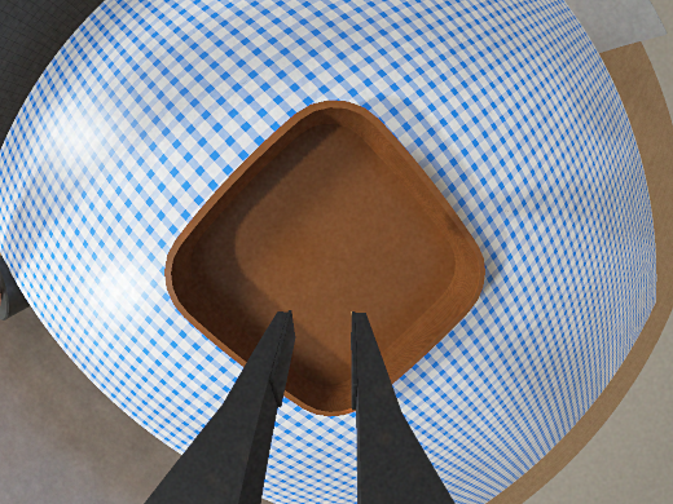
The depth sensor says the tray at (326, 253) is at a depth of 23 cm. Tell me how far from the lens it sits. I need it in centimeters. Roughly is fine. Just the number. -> 23
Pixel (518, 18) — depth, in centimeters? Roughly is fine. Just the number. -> 21
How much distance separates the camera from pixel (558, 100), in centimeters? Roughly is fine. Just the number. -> 24
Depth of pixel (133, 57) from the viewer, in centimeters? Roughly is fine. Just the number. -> 17
